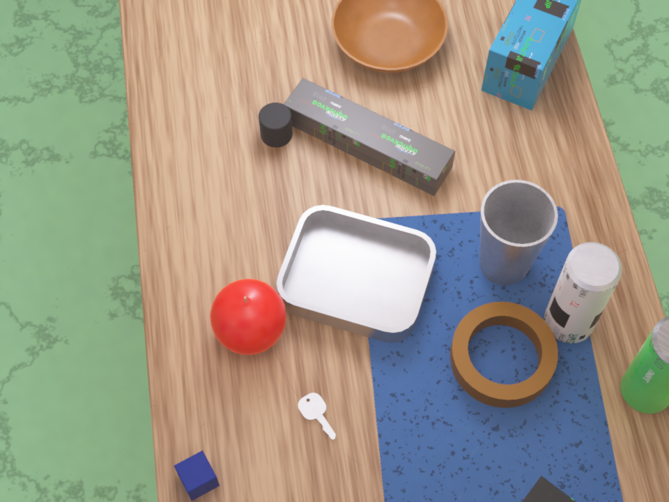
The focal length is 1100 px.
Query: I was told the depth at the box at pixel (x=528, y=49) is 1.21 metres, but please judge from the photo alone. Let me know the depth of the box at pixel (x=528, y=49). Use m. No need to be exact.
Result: 1.23
